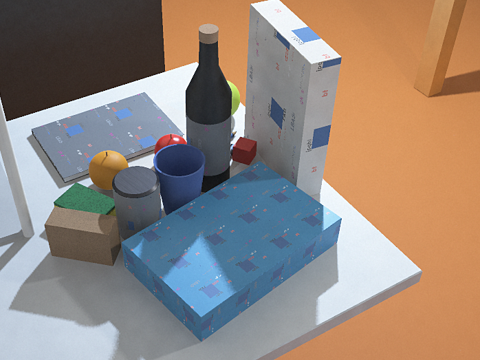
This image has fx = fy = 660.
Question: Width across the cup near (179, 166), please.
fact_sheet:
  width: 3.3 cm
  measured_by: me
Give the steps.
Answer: Physical span = 3.3 cm, as given
Answer: 3.3 cm
